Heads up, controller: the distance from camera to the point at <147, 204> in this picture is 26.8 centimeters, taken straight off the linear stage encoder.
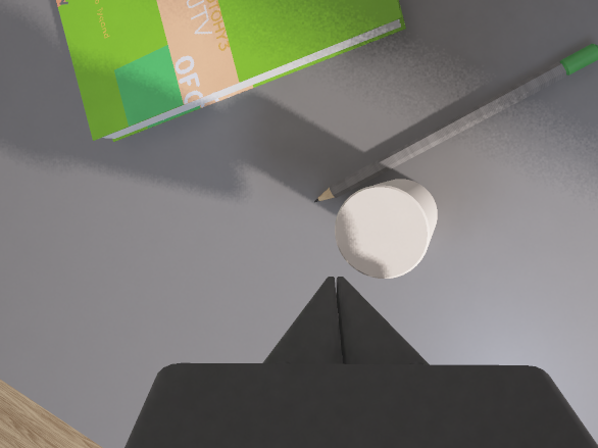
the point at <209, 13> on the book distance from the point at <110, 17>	6.7 centimeters
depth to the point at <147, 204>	26.8 centimeters
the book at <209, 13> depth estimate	21.5 centimeters
